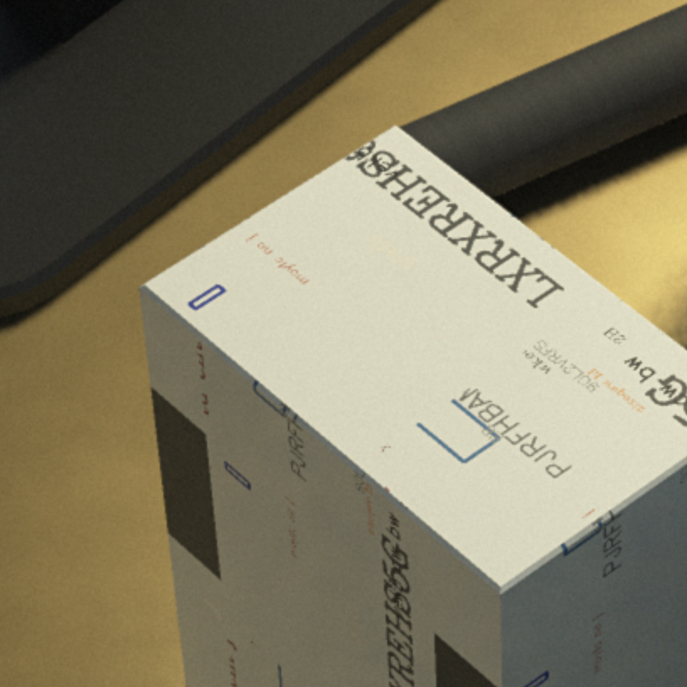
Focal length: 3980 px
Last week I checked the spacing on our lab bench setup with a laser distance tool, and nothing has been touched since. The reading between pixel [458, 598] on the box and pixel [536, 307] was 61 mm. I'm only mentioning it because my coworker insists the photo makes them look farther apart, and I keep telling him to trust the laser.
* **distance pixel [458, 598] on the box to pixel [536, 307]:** 61 mm.
